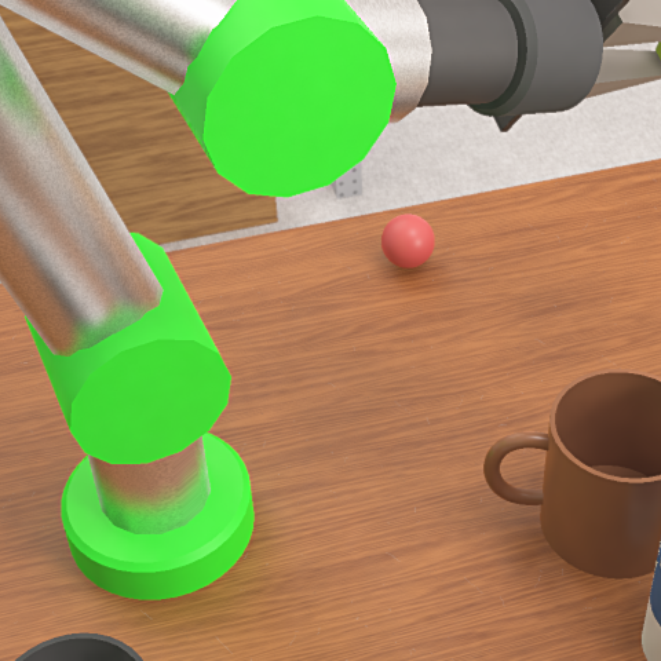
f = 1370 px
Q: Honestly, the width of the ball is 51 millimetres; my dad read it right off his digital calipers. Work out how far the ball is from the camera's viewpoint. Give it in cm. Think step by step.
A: Real size = 5.1 cm (given)
Opposite edges: (382, 241), (434, 241)
Size in the image = 434 - 382 = 52 px
Depth = focal length · real size / size in the image = 1370 · 5.1 / 52 = 134.4 cm
